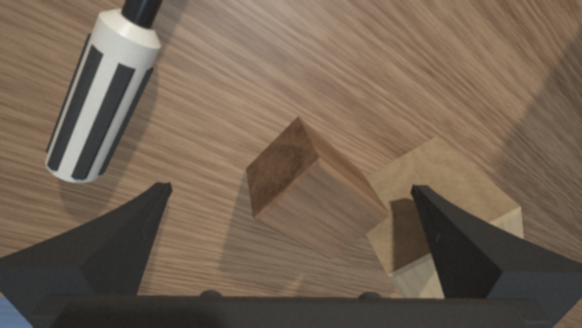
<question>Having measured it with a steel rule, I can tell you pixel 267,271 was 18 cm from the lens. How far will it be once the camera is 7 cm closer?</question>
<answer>11 cm</answer>
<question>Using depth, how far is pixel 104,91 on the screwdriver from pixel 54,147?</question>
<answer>about 3 cm</answer>
